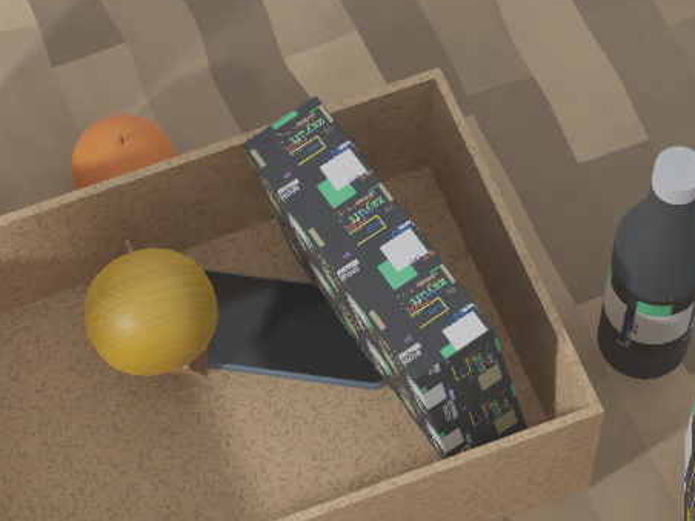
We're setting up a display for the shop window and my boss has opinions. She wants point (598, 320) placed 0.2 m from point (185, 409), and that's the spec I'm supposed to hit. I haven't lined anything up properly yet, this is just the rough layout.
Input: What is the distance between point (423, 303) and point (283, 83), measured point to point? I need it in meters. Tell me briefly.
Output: Approximately 0.3 m.
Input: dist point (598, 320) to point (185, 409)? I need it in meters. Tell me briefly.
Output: Around 0.3 m, point to point.
